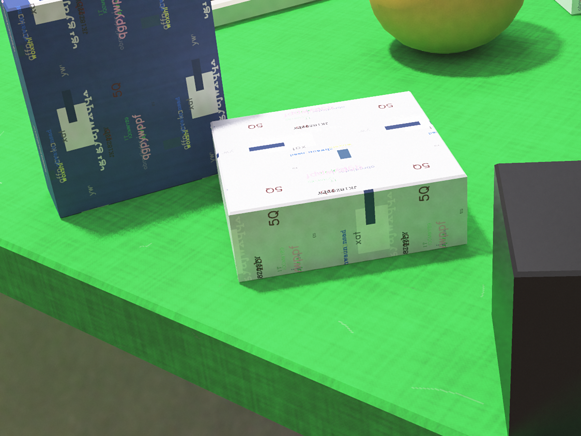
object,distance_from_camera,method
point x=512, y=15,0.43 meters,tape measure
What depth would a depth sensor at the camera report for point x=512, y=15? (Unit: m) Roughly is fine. 0.43 meters.
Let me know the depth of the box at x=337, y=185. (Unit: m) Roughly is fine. 0.3 meters.
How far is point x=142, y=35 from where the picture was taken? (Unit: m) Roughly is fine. 0.33 meters.
